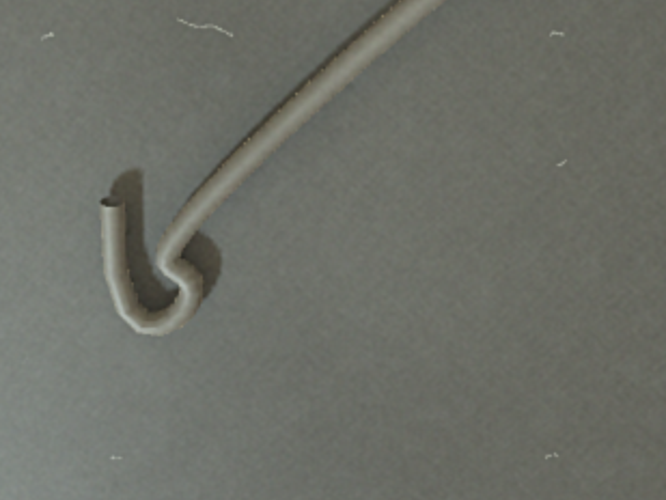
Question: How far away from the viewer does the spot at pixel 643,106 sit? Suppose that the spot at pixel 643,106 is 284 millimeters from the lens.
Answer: 284 millimeters

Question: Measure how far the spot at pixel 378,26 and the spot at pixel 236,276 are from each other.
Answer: Approximately 81 millimeters

